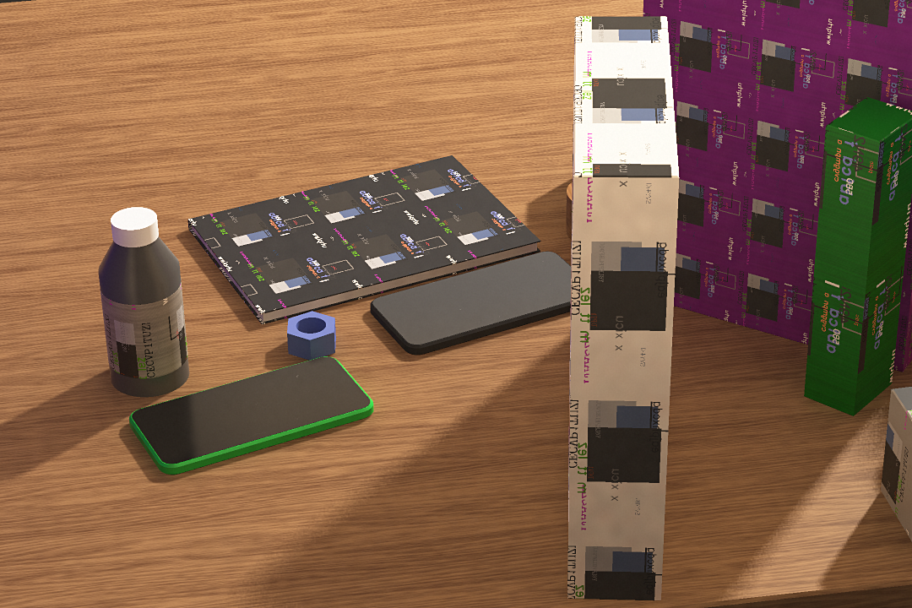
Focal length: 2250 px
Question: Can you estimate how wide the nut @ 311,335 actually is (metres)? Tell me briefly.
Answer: Roughly 0.03 m.

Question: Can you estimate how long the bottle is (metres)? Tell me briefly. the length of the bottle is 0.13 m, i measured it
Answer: It's 0.13 m, as stated.

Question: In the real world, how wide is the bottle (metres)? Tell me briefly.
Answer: 0.05 m wide.

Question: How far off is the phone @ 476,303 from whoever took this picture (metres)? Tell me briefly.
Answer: That's 1.58 m.

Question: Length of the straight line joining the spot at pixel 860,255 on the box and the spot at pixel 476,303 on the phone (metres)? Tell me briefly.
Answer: Straight line: 0.29 m.

